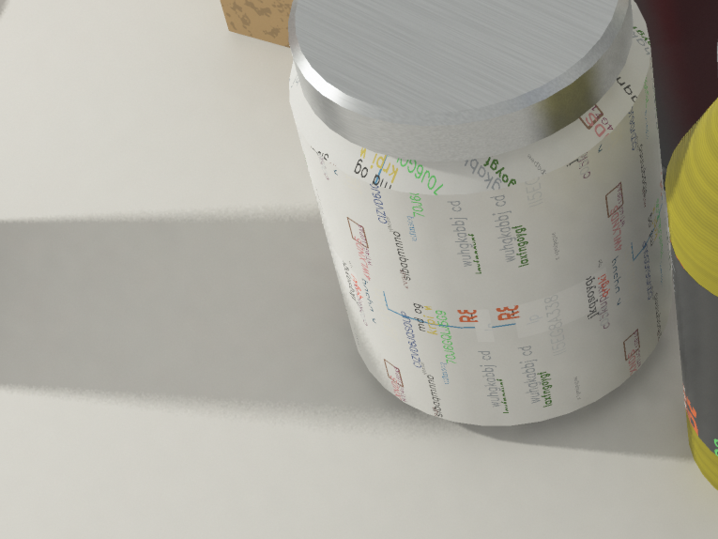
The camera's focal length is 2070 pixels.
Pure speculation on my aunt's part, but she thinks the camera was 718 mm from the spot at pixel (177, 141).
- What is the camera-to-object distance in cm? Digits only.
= 61.3
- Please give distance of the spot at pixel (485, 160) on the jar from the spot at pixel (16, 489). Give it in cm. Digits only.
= 16.5
